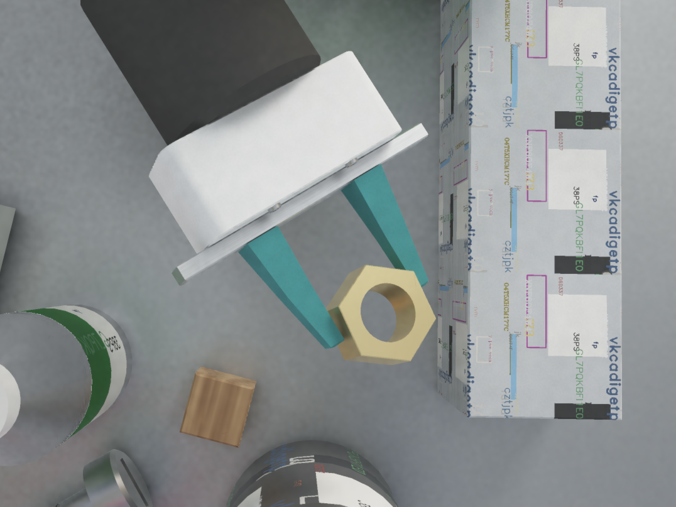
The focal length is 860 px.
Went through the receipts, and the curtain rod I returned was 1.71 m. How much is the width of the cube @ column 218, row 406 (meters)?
Around 0.029 m

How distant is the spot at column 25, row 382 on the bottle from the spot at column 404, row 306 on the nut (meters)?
Around 0.139 m

